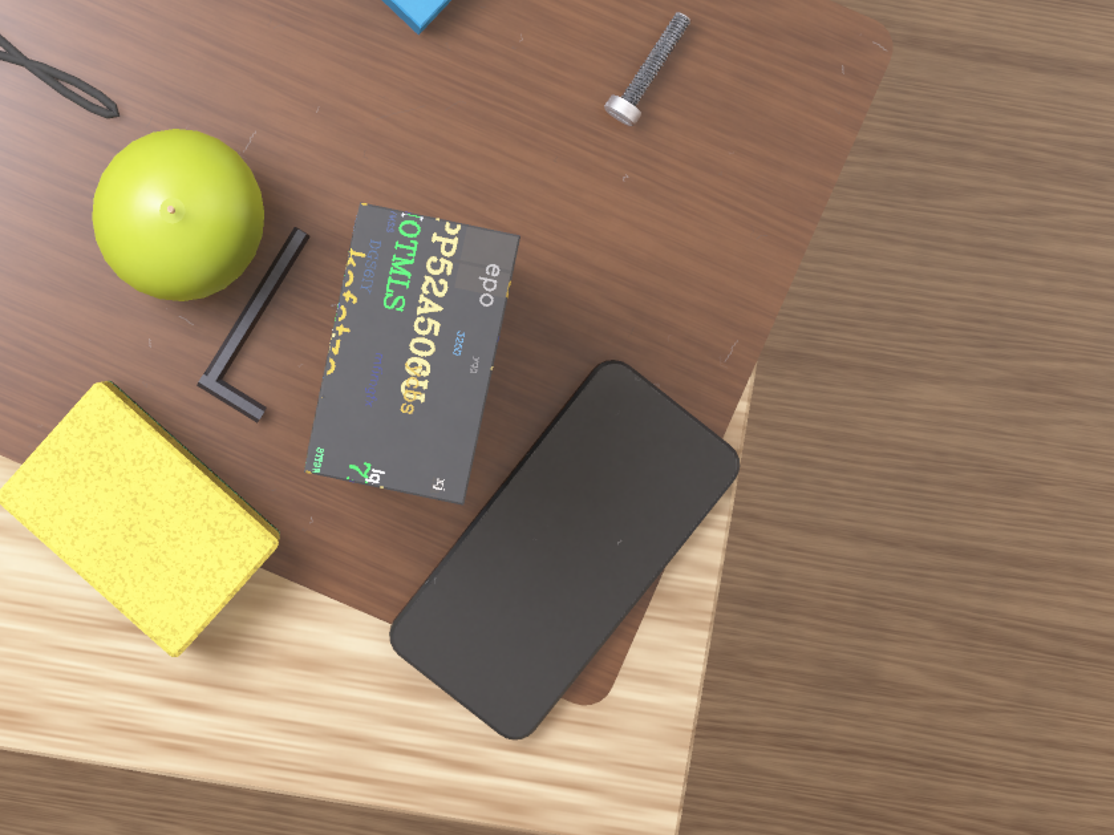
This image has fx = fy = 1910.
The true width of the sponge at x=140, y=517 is 6.9 cm.
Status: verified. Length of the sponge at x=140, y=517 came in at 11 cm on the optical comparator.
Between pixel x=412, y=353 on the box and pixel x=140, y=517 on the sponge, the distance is 18 cm.
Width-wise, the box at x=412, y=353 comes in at 6.4 cm.
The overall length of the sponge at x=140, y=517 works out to 11 cm.
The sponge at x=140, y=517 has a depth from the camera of 85.8 cm.
